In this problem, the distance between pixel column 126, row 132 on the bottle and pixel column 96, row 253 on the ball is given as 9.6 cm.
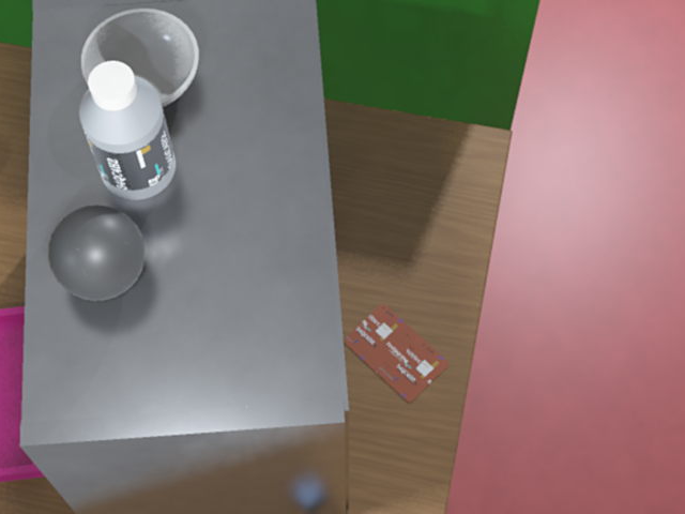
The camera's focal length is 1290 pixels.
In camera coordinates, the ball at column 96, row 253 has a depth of 98.4 cm.
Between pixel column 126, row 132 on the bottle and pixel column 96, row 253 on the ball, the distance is 9.6 cm.
